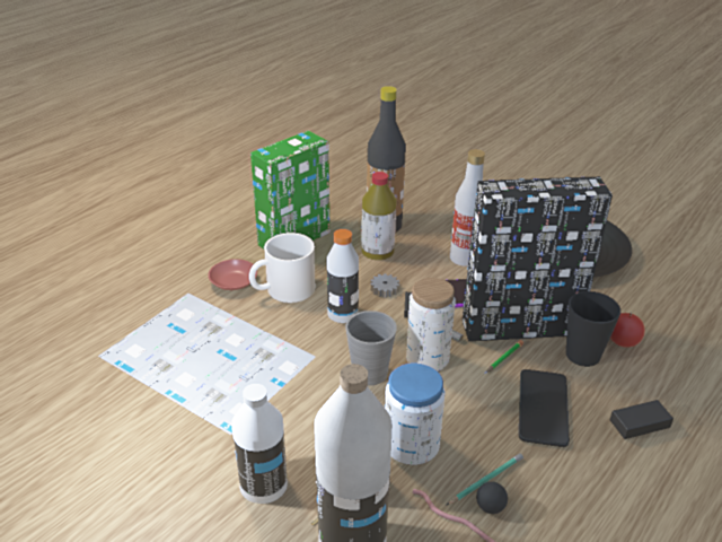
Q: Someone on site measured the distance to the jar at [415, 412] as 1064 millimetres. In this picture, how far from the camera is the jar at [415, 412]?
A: 1064 millimetres
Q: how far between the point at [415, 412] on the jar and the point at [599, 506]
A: around 287 millimetres
